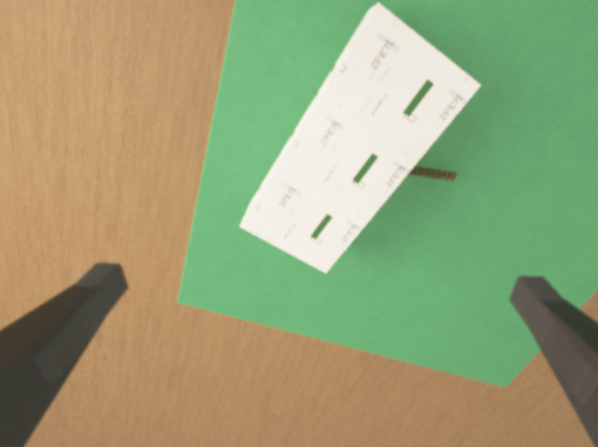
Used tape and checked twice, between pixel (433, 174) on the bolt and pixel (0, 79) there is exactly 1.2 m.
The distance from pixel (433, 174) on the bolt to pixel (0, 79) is 1.2 m.
